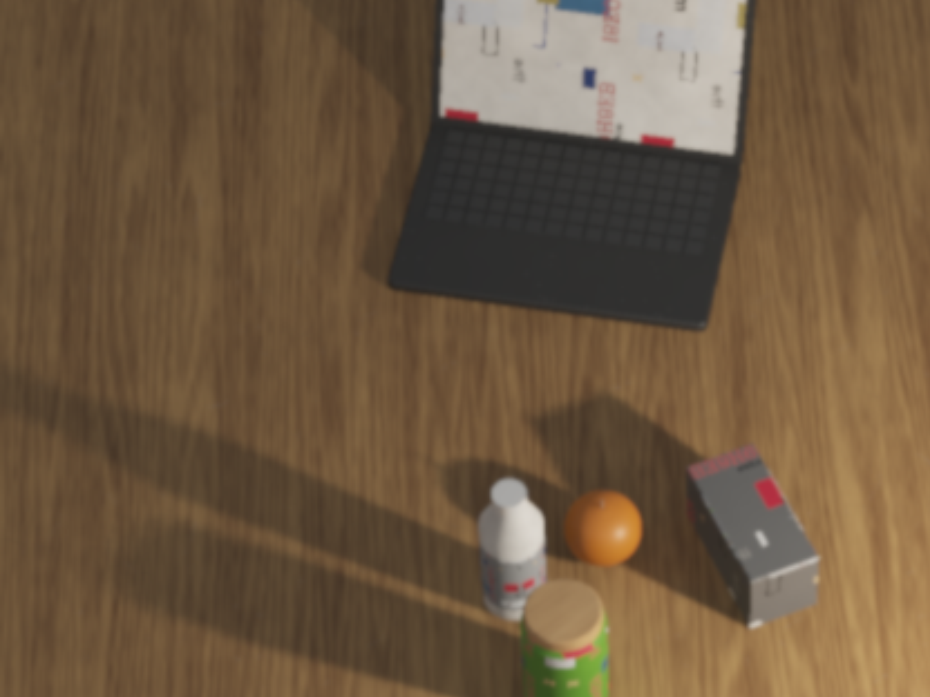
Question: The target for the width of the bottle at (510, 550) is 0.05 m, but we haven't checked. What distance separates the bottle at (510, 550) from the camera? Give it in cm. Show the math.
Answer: Actual span ≈ 5.4 cm
Endpoints: (482, 552), (544, 548)
Span in pixels = √((544 - 482)² + (552 - 548)²) = 62 px
Focal length ≈ 4120 px
Depth = focal length · actual span / span in pixels = 4120 · 5.4 / 62 = 358.8 cm
